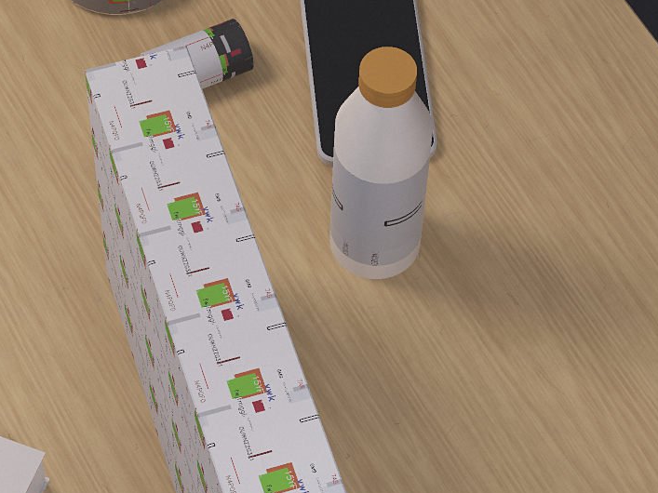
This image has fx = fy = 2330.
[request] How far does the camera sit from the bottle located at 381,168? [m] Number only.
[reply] 1.245
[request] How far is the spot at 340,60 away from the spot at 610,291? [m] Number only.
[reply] 0.219
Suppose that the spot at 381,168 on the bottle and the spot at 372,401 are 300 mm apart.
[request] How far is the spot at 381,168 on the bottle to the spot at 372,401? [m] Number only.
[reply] 0.3
